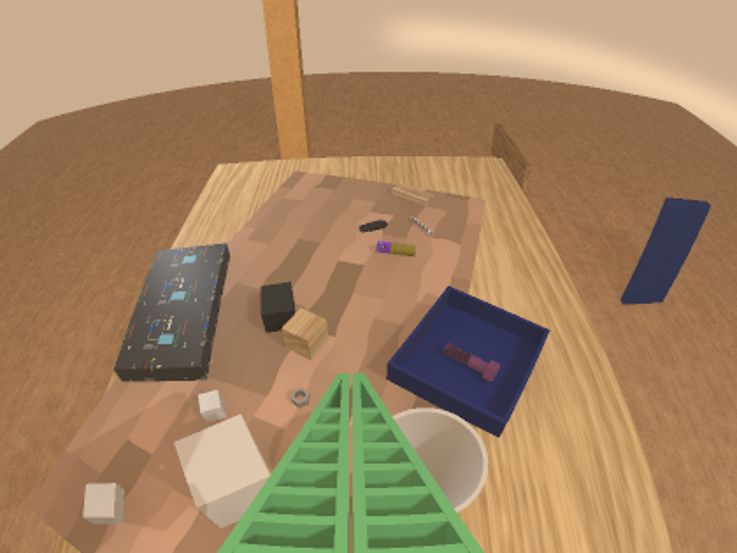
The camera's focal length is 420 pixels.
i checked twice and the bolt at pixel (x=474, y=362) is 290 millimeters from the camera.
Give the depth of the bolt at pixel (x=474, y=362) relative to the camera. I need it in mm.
290 millimeters
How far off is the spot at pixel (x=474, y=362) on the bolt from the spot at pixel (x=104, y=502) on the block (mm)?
271 millimeters
